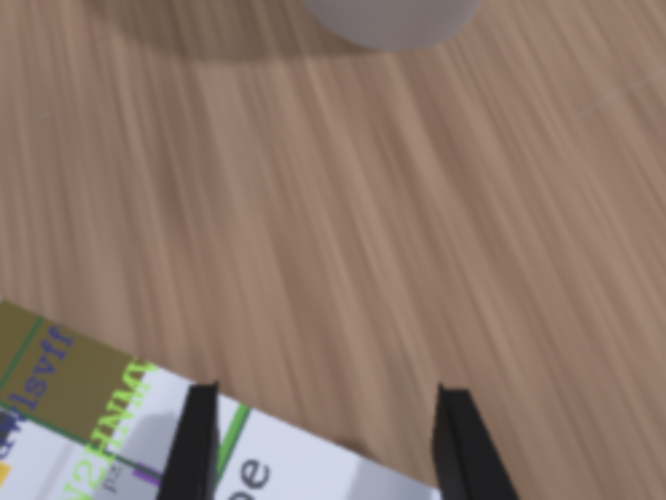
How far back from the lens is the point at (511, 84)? The point at (511, 84) has a depth from the camera of 233 mm.
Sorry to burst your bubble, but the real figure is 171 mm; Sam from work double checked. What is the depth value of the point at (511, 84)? The camera sees the point at (511, 84) at a depth of 171 mm.
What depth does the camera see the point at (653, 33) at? The scene depth at the point at (653, 33) is 181 mm.
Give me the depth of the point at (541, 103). The point at (541, 103) is at a depth of 170 mm.
